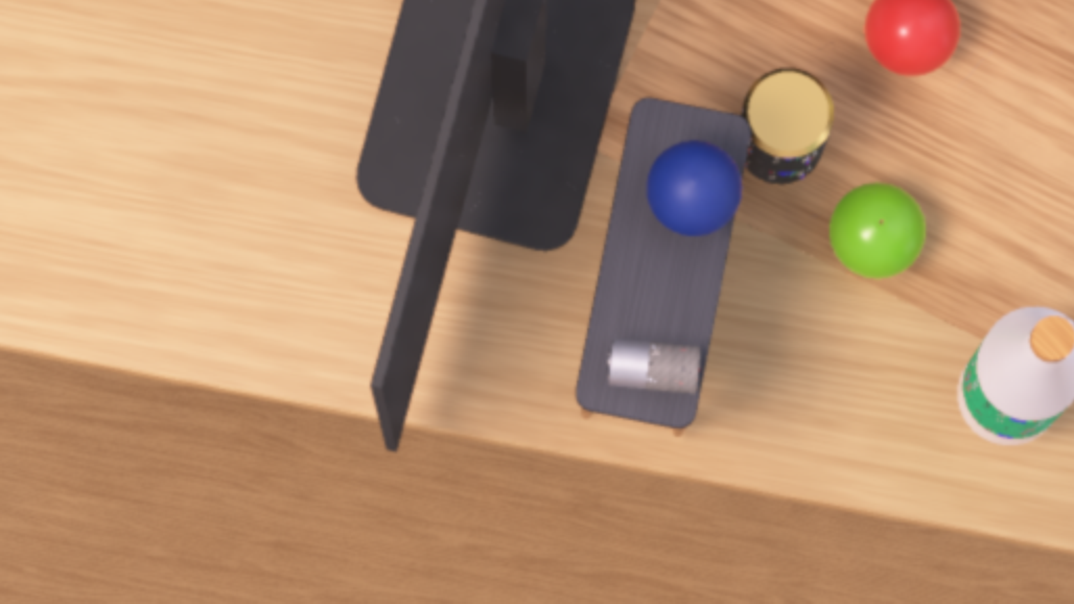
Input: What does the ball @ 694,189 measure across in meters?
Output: About 0.06m.
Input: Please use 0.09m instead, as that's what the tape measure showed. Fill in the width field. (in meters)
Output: 0.09m
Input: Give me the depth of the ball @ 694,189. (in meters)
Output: The camera is 4.46m from the ball @ 694,189.
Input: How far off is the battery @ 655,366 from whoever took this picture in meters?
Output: 4.47m.
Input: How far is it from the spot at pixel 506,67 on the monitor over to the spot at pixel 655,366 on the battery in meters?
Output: I get 0.32m.
